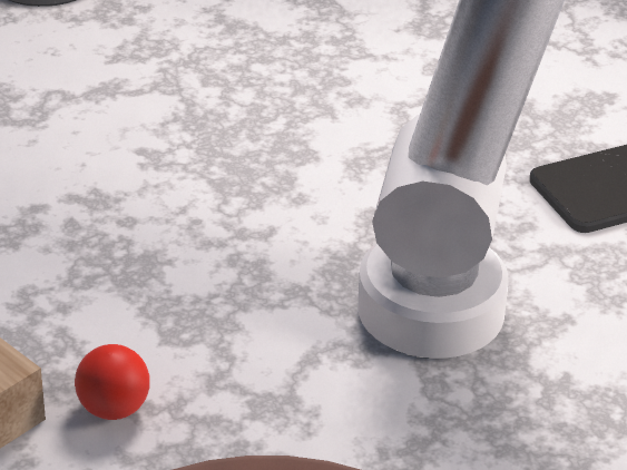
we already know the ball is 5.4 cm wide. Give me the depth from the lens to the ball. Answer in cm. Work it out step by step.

Real size ≈ 5.4 cm (from the question)
Edges: (75, 382), (149, 382)
Apparent size = 149 − 75 = 74 px
Focal length ≈ 1760 px
Distance from the camera = focal length × real size / apparent size = 1760 × 5.4 / 74 = 128.4 cm
